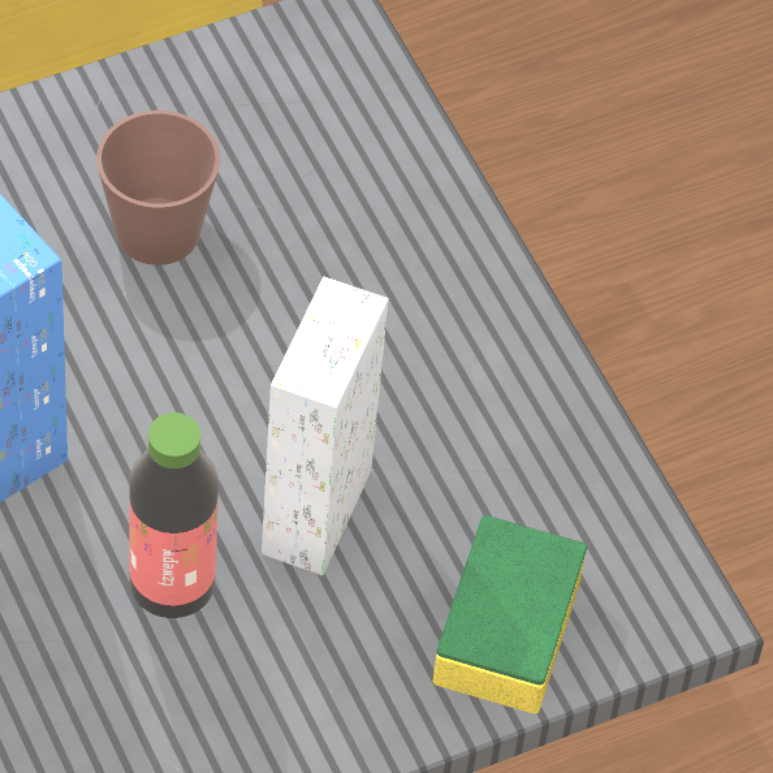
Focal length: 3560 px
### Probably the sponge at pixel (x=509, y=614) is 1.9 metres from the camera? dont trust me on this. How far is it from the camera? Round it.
About 2.1 metres

